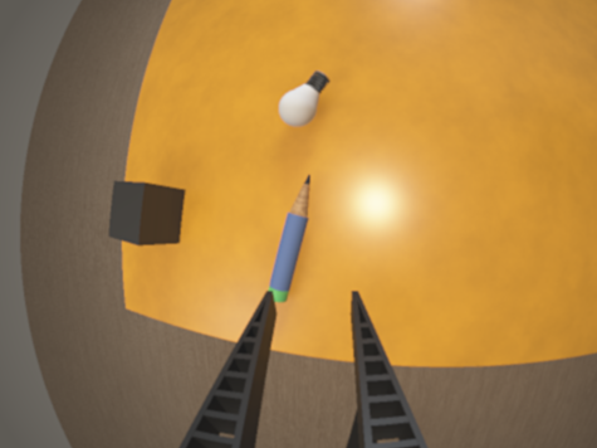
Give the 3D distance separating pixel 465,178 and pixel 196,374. 149 cm
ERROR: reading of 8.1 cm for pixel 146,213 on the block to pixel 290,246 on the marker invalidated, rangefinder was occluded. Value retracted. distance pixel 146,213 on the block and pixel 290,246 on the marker 14.1 cm
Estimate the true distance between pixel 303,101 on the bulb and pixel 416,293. 17.9 cm
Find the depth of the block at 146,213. 23.2 cm
